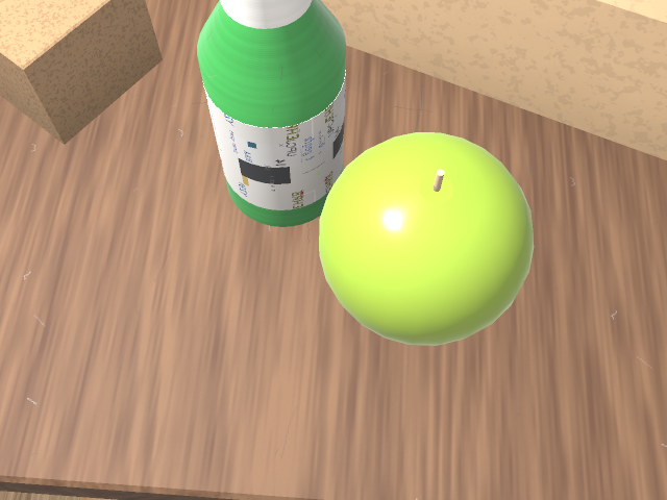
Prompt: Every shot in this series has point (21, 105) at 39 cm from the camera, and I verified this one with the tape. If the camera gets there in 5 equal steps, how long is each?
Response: 7.8 cm

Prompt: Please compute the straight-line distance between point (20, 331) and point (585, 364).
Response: 25.5 cm

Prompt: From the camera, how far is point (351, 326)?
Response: 34.8 cm

